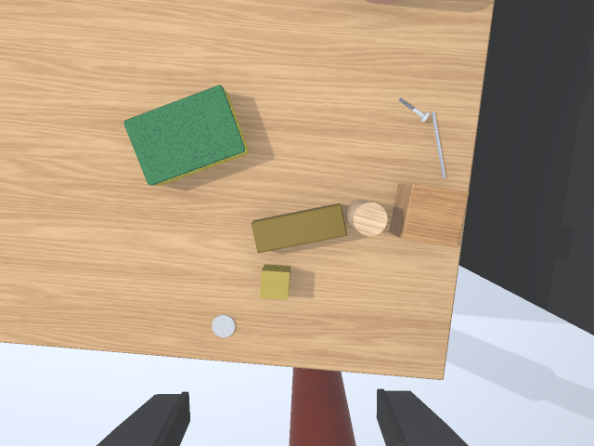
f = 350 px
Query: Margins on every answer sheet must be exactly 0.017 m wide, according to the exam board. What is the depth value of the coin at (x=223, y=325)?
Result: 0.39 m
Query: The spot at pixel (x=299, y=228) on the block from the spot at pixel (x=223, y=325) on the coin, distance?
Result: 0.14 m
